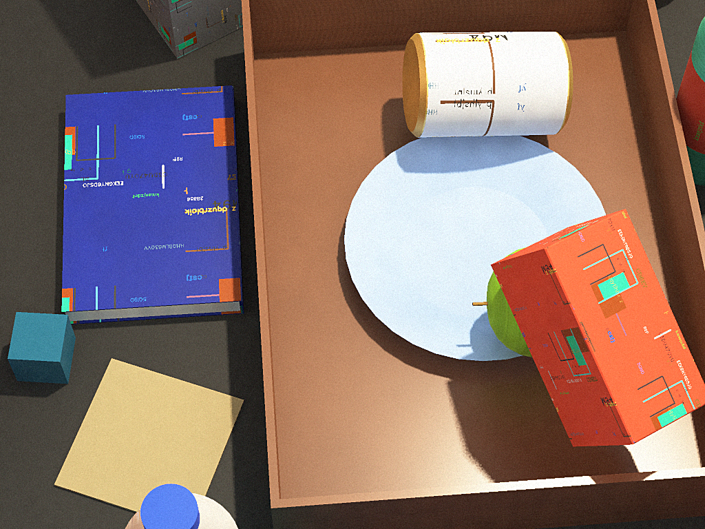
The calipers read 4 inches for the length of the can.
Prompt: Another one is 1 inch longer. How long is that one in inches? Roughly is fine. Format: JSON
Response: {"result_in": 5}

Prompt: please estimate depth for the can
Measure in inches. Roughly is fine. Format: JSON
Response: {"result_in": 36}

